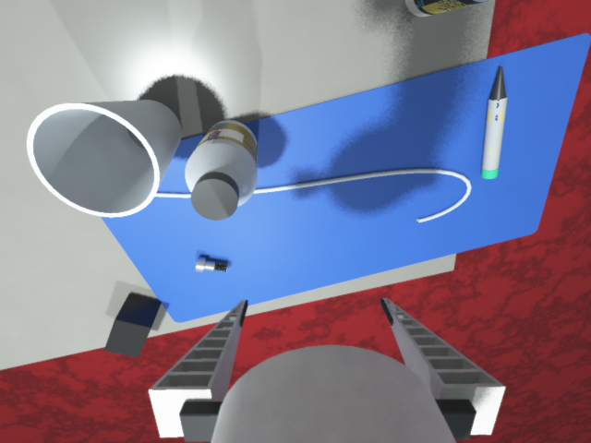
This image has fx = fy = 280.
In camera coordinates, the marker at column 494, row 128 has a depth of 297 mm.
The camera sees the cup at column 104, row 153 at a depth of 232 mm.
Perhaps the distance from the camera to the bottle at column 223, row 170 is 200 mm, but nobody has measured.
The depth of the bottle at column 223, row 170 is 188 mm.
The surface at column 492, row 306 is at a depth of 1572 mm.
